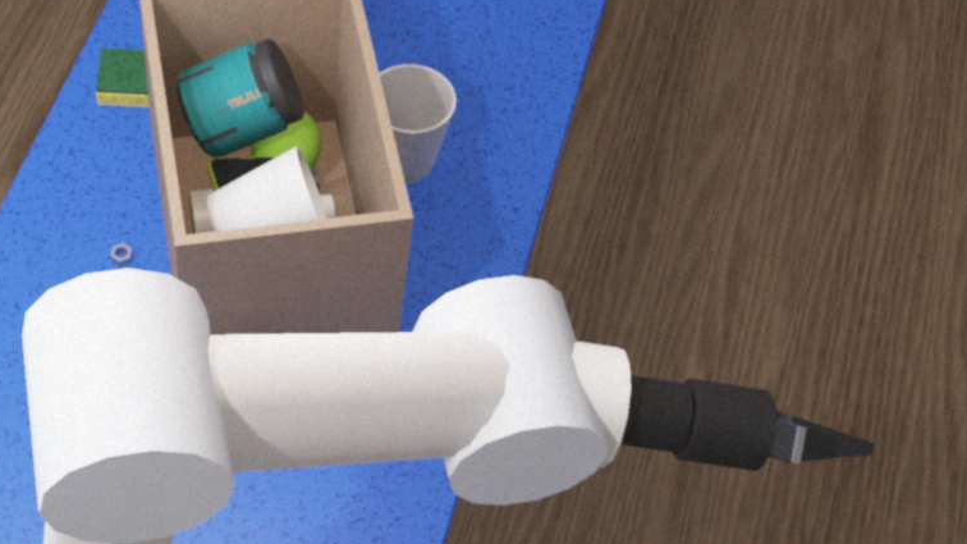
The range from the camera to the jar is 1.53 m.
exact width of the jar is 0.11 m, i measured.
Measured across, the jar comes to 0.11 m.
